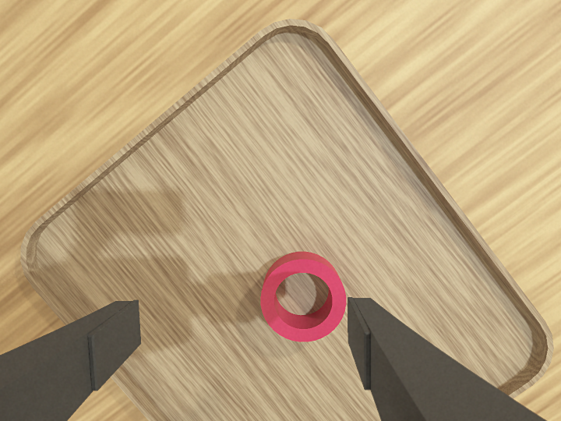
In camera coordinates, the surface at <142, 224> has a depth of 8.1 in.
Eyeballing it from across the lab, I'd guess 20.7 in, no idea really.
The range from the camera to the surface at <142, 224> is 8.1 in.
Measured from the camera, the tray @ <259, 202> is 8 in away.
